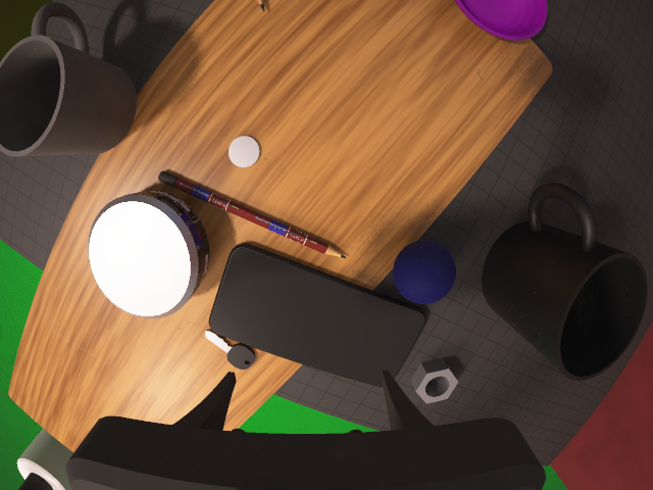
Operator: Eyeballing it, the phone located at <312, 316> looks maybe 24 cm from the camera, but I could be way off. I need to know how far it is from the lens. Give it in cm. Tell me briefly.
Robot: I'd say 24.4 cm.
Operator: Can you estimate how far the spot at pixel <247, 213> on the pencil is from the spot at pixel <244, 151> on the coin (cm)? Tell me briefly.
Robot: That's roughly 4.1 cm.
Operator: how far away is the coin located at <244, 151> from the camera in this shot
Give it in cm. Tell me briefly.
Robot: The depth is 22.1 cm.
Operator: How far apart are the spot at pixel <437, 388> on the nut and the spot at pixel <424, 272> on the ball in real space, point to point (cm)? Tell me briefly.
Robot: They're about 12.7 cm apart.
